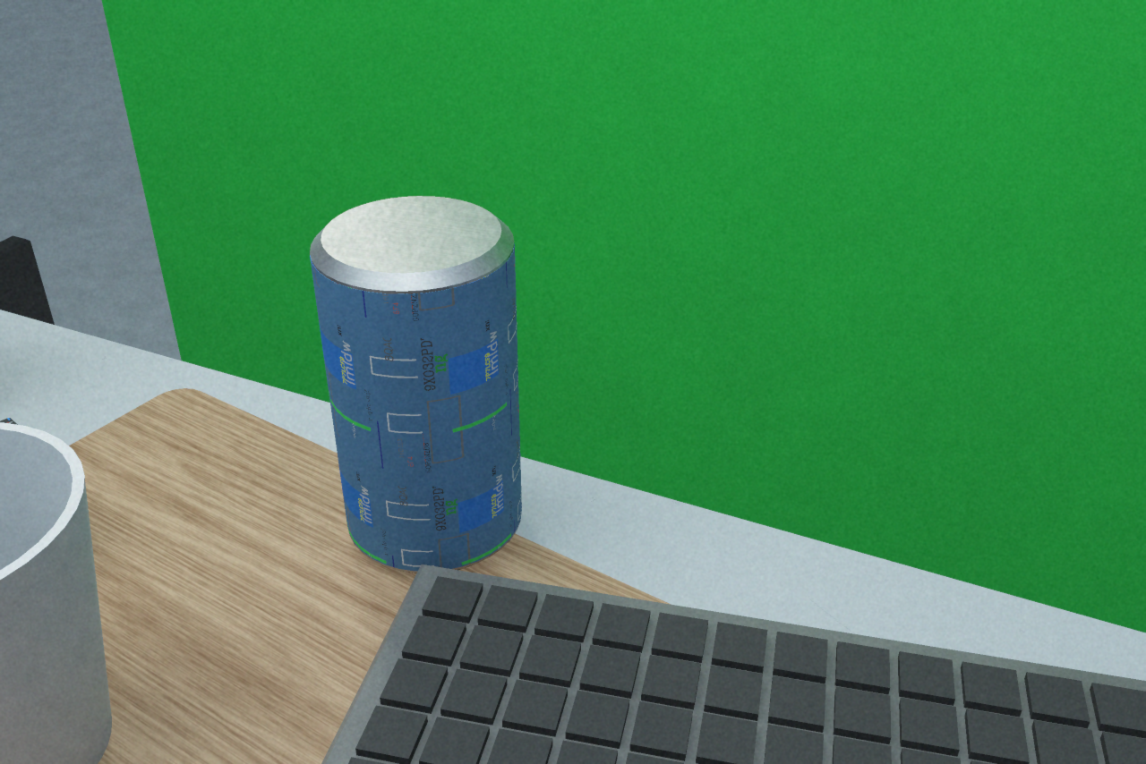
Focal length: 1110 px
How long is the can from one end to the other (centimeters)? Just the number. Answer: 13
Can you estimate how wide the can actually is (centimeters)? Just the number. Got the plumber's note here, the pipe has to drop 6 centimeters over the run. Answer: 6
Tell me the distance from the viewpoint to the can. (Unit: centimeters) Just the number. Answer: 35
